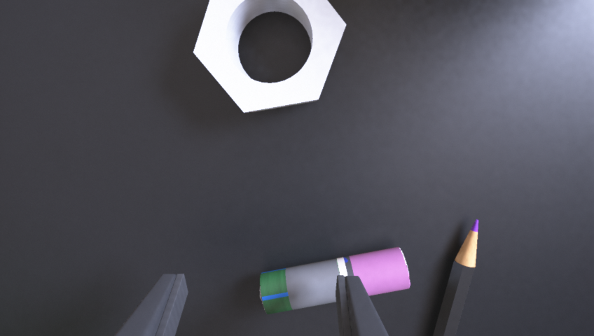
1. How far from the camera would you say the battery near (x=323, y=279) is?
13 cm
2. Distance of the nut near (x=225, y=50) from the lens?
11 cm
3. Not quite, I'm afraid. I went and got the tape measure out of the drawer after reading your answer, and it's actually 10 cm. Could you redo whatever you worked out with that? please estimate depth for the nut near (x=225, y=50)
10 cm
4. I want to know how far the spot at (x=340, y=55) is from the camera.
12 cm
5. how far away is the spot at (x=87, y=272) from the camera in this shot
13 cm
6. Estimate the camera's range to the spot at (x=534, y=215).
12 cm
